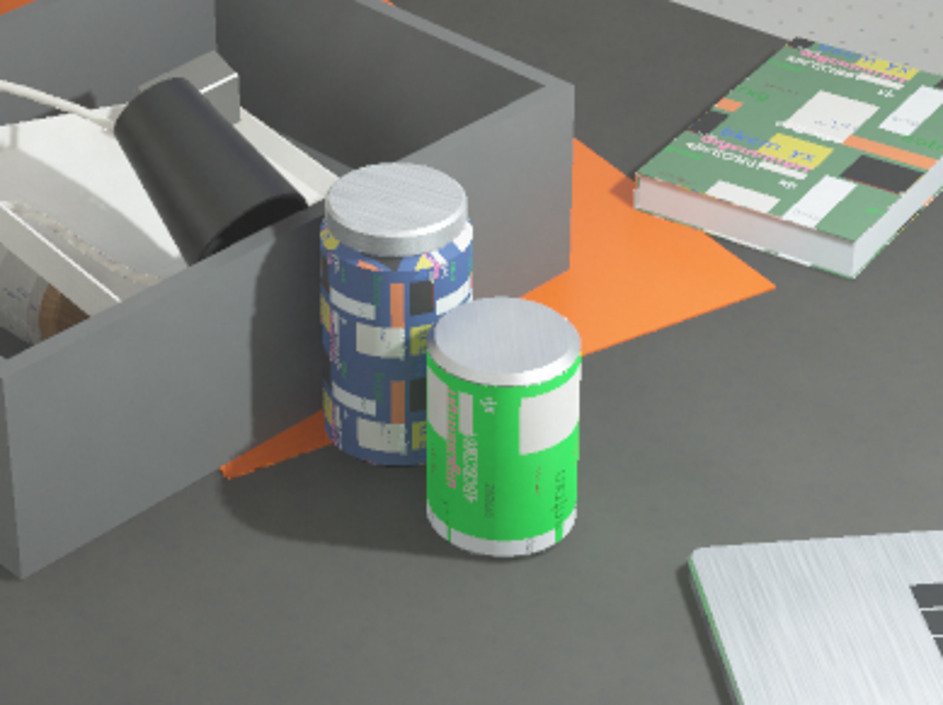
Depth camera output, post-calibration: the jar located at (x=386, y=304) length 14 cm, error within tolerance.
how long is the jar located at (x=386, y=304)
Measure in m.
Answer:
0.14 meters
